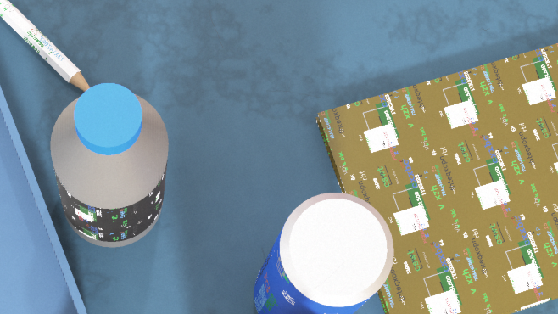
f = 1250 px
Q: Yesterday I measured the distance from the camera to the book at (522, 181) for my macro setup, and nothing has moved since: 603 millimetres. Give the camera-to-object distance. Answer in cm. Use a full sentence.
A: The distance from the camera to the book at (522, 181) is 60.3 cm.
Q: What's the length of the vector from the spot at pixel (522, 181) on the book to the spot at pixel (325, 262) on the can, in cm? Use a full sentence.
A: A straight line from the spot at pixel (522, 181) on the book to the spot at pixel (325, 262) on the can would be 16.5 cm long.
